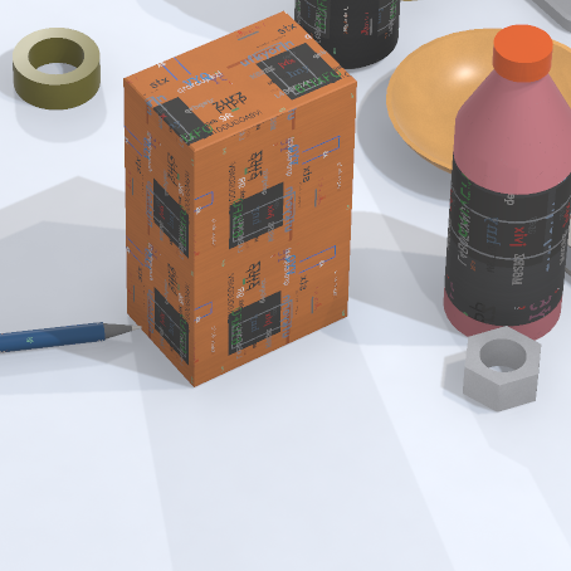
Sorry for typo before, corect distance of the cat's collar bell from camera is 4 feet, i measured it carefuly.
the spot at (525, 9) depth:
7.4 feet
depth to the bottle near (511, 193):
6.5 feet
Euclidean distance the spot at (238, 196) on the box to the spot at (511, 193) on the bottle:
0.5 feet
